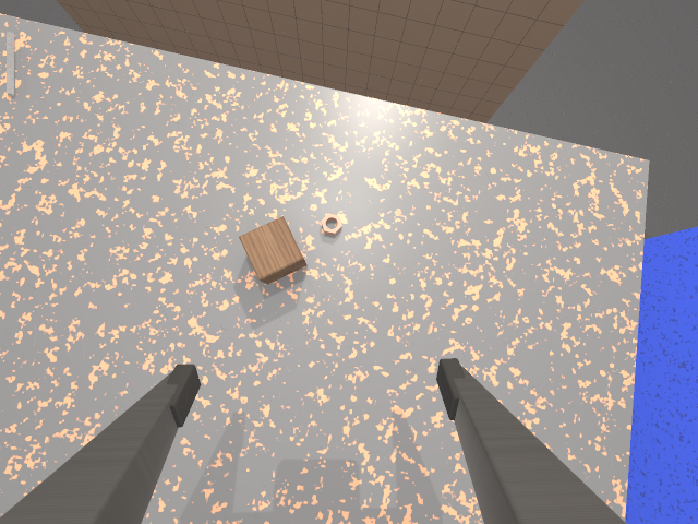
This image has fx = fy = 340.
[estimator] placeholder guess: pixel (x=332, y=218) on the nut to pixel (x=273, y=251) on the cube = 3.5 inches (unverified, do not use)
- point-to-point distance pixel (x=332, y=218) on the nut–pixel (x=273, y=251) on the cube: 2.6 inches
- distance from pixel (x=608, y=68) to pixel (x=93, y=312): 57.6 inches
